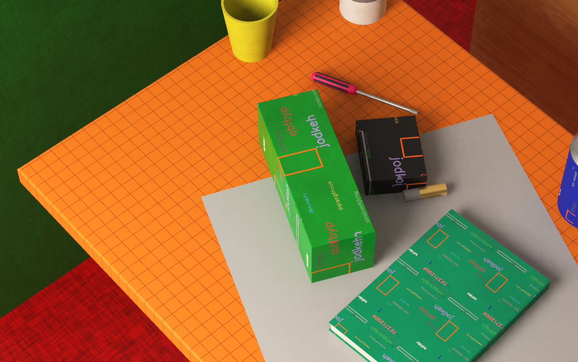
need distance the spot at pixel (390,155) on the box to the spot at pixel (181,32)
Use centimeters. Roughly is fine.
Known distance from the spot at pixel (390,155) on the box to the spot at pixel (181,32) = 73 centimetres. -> 73 centimetres.
